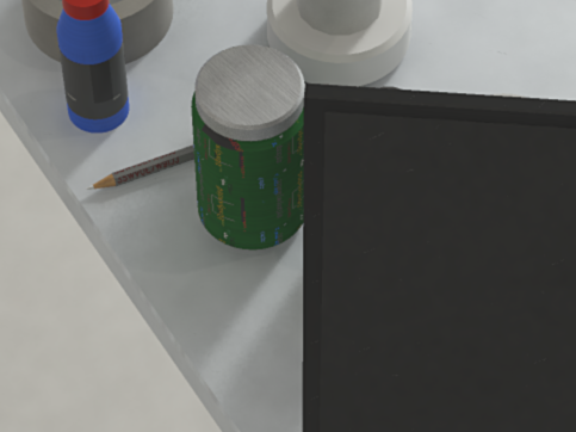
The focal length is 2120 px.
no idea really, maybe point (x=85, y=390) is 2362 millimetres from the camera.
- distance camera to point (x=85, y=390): 2413 millimetres
